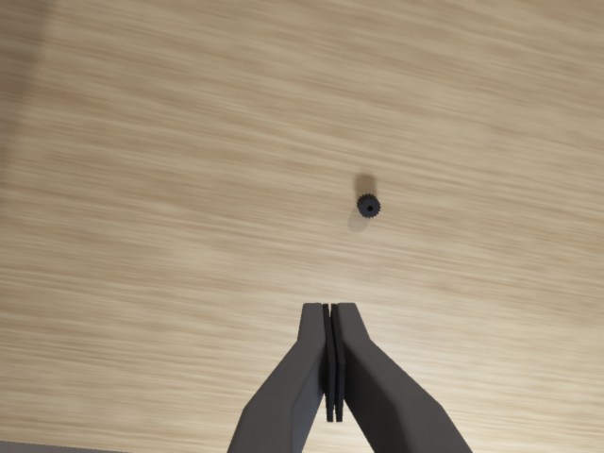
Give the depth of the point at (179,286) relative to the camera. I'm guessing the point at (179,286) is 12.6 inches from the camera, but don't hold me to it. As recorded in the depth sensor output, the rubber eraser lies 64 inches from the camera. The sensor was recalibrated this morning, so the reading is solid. 14.9 inches
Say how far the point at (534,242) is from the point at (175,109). 14 inches
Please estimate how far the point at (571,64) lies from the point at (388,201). 7.1 inches
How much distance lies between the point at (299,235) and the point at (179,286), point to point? 5.1 inches
